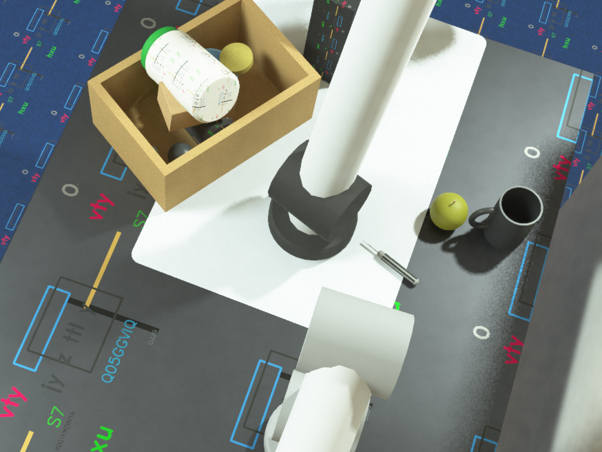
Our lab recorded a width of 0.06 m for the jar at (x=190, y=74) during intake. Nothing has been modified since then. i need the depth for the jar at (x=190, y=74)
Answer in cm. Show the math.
Real size: about 6.0 cm, as given
Edges: (172, 93), (207, 52)
Apparent size = sqrt((207 - 172)^2 + (93 - 52)^2) = 54 px
Focal length: about 1050 px
Distance = focal length * real size / apparent size = 1050 * 6.0 / 54 = 116.7 cm
